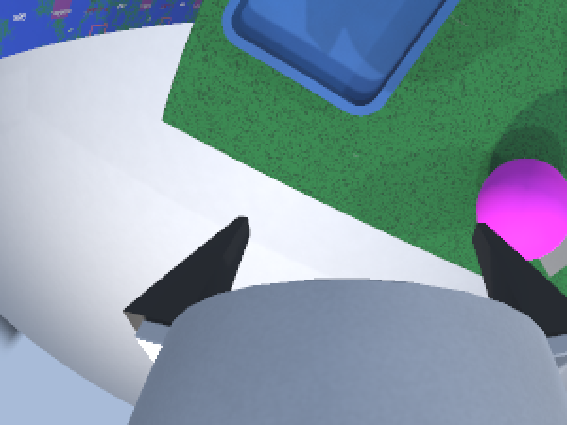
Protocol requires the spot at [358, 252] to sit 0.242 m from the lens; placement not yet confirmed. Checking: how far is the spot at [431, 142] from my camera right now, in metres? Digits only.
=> 0.219
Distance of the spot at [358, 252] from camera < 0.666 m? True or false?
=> false
